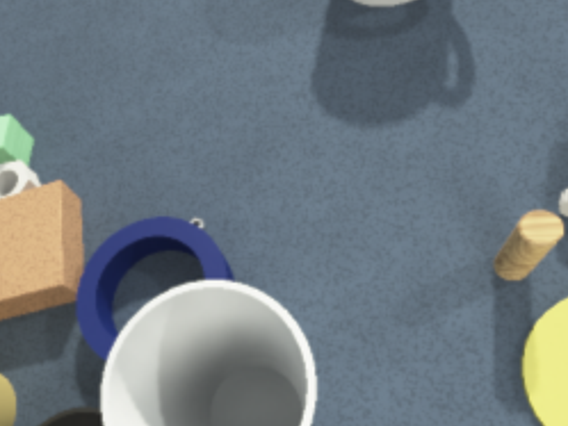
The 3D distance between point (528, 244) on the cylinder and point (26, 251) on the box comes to 30.5 cm.
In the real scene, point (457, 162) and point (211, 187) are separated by 16.4 cm, point to point.
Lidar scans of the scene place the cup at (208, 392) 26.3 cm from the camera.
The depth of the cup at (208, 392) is 26.3 cm.
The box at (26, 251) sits 31.1 cm from the camera.
